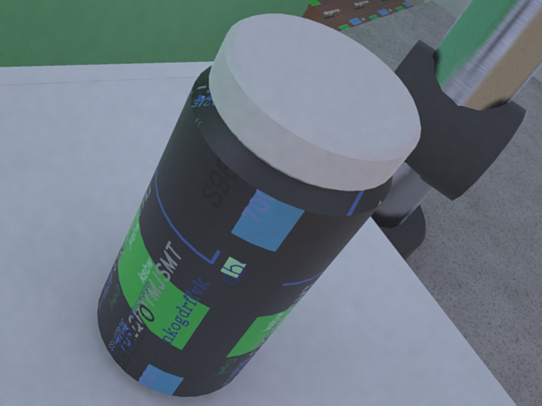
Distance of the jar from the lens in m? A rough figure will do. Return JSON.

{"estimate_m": 0.16}

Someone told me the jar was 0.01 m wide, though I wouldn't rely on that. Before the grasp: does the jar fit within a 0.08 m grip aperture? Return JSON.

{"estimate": true}

